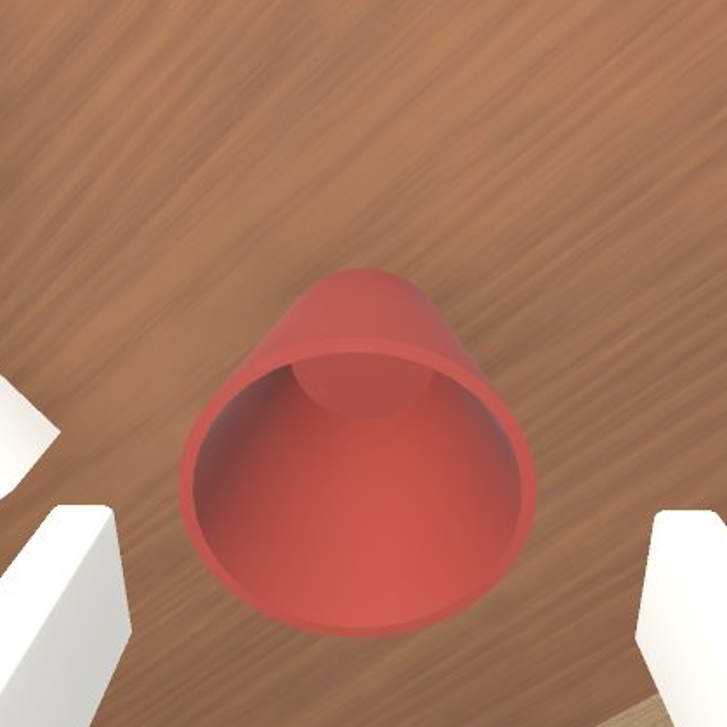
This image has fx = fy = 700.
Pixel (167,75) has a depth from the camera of 0.183m.
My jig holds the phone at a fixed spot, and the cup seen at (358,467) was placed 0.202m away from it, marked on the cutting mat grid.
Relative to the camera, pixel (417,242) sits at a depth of 0.201m.
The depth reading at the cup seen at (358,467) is 0.202m.
